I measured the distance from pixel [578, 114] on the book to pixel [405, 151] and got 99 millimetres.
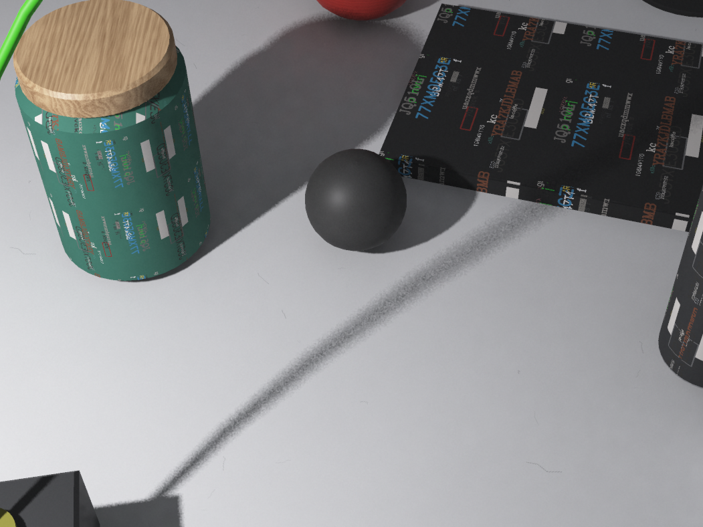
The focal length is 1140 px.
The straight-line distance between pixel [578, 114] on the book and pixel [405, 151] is 99 millimetres.
